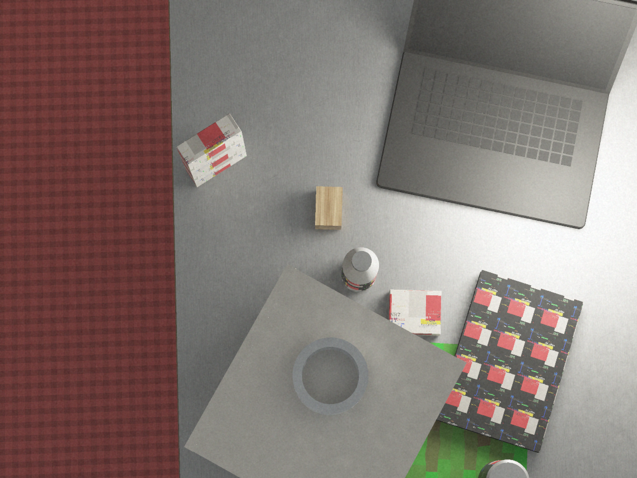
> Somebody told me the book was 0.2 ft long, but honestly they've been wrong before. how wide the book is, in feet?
About 0.6 ft across.
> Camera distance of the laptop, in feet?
I'd say 8.1 ft.
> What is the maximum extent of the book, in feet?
My estimate is 0.8 ft.
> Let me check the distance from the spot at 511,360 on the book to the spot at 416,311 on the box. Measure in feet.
Straight line: 0.6 ft.
